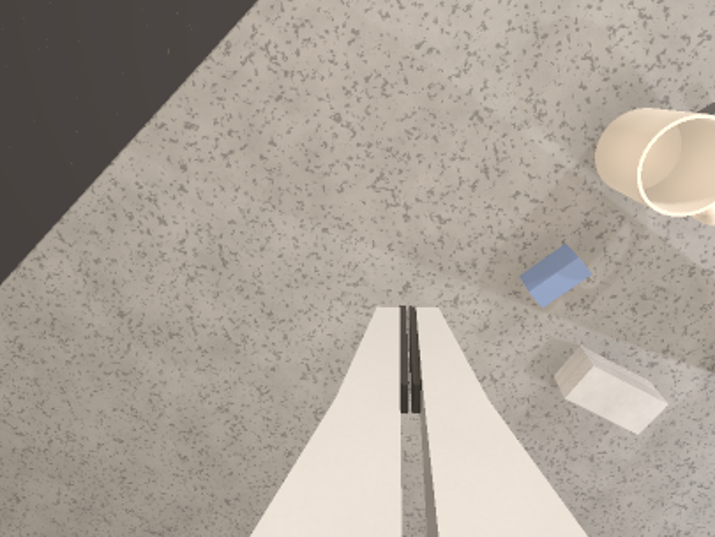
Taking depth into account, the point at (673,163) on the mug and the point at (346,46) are 341 mm apart.
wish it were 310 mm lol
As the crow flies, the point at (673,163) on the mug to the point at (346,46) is 341 mm.
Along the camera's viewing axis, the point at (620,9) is 303 mm out.
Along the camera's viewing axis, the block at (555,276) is 389 mm out.
